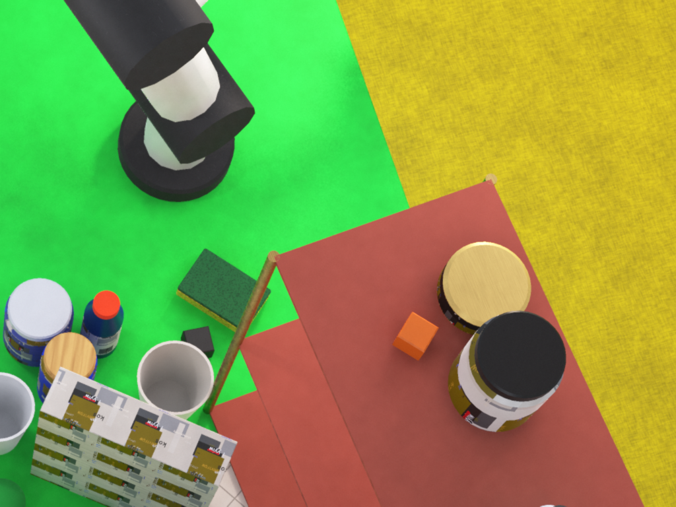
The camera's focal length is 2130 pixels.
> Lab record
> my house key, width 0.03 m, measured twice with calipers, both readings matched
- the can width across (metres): 0.09
